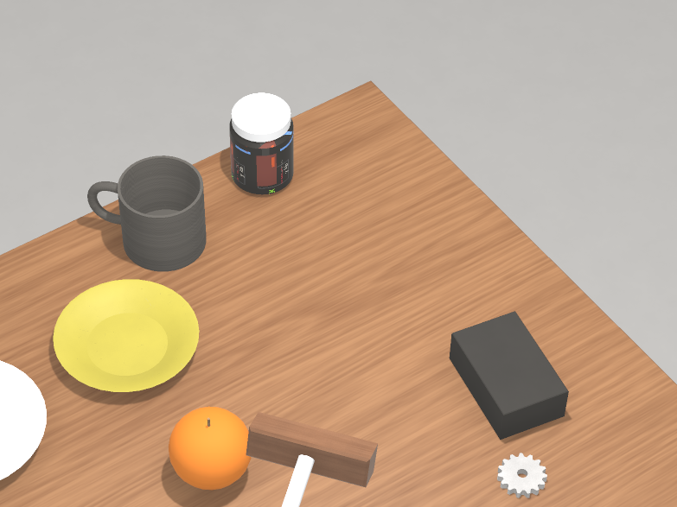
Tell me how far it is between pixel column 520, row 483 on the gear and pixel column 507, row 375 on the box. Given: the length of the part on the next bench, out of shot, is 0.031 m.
Estimated: 0.11 m.
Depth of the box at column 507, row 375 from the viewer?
Close to 1.81 m.
